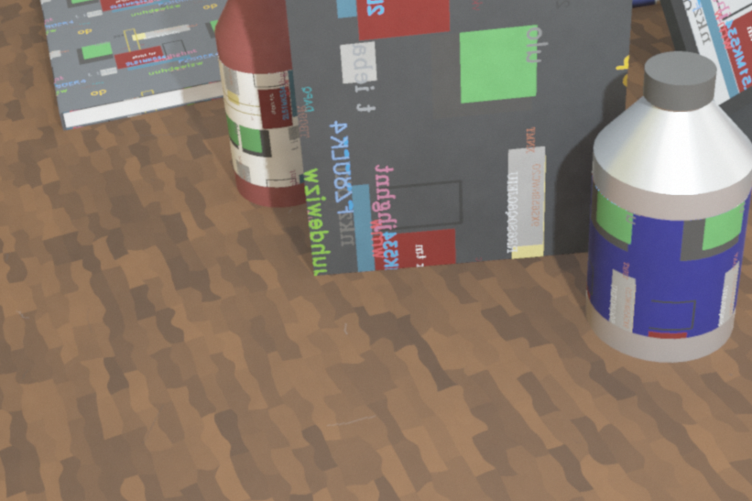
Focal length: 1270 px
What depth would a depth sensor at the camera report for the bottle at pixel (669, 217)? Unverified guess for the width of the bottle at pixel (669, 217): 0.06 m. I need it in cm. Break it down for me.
Actual size ≈ 6.8 cm
Edge pixels: (591, 196), (747, 216)
Size in pixels = √((747 − 591)² + (216 − 196)²) = 157 px
Depth = focal length × actual size ÷ size in pixels = 1270 × 6.8 ÷ 157 = 55.0 cm
